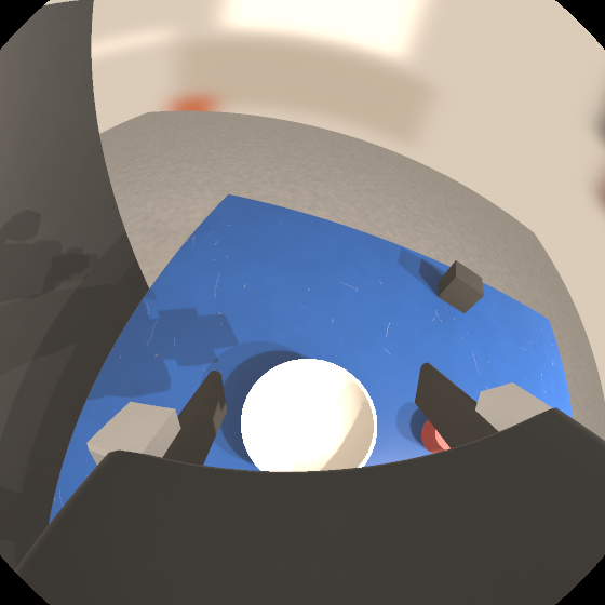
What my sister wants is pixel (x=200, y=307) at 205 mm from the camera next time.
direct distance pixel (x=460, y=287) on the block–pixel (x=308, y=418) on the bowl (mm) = 251
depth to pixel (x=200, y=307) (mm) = 231
